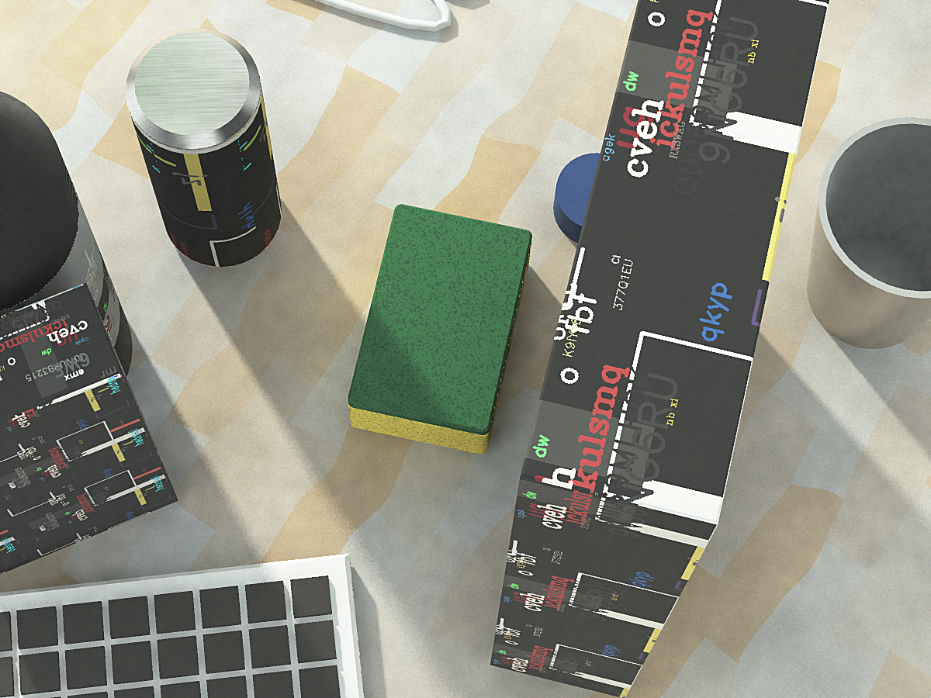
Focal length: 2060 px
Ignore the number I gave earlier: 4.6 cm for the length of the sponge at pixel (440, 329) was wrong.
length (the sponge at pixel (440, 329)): 10 cm
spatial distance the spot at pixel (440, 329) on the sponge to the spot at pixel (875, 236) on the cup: 20.8 cm
